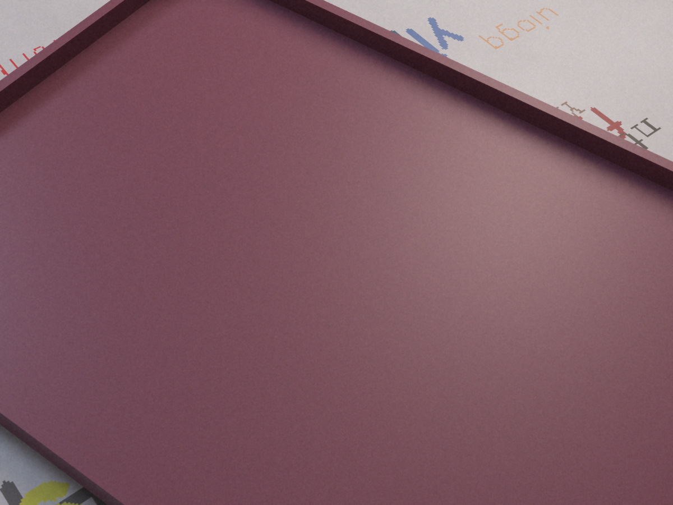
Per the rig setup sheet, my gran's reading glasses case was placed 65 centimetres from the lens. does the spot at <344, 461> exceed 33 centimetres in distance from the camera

no

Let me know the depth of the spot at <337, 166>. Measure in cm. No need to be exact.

29 centimetres

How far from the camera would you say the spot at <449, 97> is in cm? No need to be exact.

31 centimetres

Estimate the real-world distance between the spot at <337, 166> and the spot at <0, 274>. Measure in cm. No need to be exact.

10 centimetres

